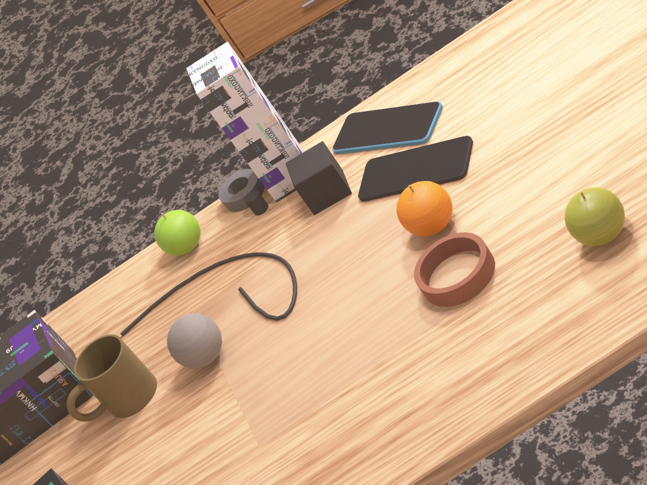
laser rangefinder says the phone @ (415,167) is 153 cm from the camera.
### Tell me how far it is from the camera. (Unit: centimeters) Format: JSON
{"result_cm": 153}

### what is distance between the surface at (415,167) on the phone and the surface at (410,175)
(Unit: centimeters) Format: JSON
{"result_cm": 1}

